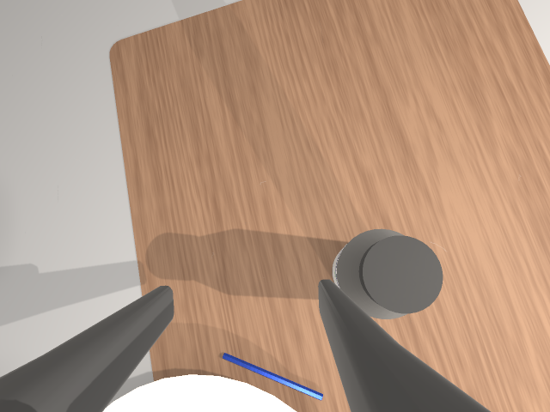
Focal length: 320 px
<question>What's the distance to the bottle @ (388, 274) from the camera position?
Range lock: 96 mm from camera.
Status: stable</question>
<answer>96 mm</answer>
